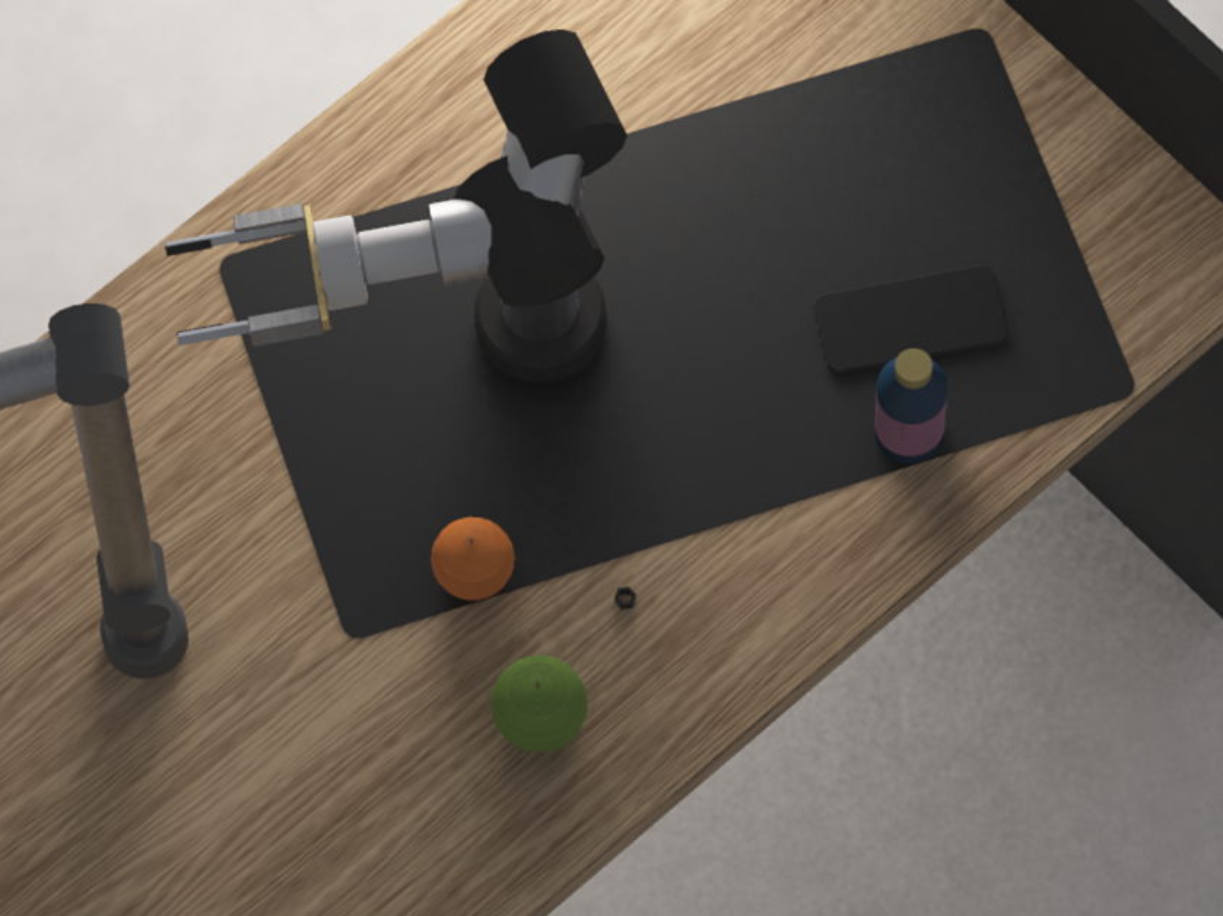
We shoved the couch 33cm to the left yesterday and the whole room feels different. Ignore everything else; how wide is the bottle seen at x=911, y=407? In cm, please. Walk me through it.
Distance from the camera ≈ 483.2 cm
Endpoints: (876, 404), (944, 408)
Span in pixels = √((944 - 876)² + (408 - 404)²) = 68 px
Focal length ≈ 5910 px
Actual span = distance from the camera · span in pixels / focal length = 483.2 · 68 / 5910 = 5.6 cm
